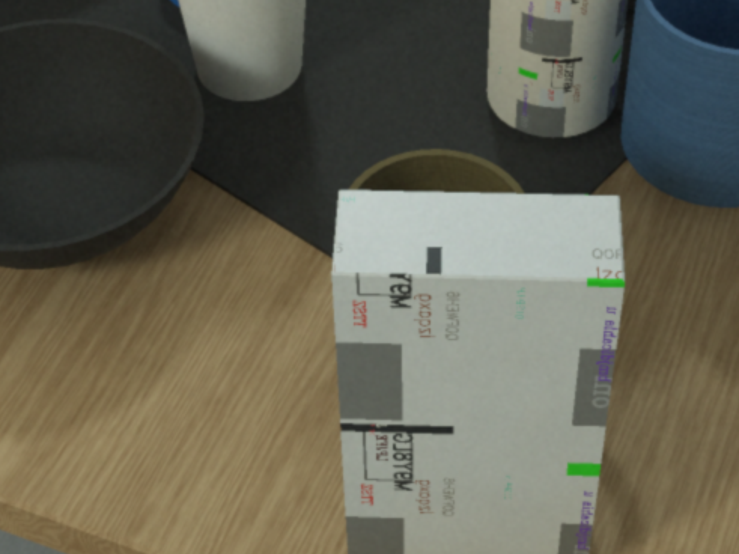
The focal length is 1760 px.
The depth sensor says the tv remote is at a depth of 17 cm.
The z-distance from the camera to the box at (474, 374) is 57.9 cm.
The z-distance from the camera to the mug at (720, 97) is 73.7 cm.
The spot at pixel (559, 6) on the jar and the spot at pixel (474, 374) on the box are 22.9 cm apart.
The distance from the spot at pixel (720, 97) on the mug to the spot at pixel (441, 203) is 21.9 cm.
